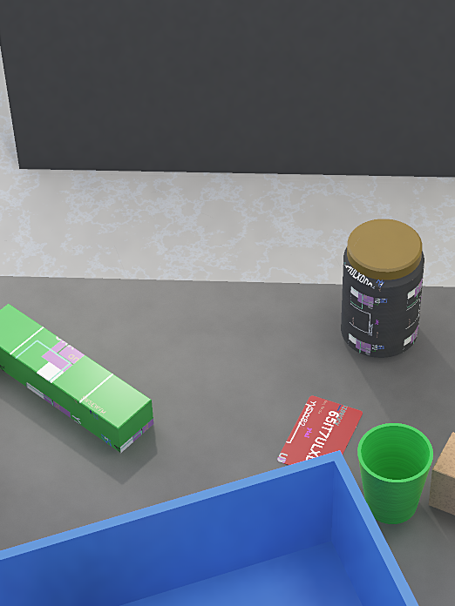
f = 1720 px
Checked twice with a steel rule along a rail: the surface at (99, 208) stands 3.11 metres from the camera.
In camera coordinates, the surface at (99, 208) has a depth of 3.11 metres.
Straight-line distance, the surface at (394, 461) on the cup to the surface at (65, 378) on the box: 0.32 metres.
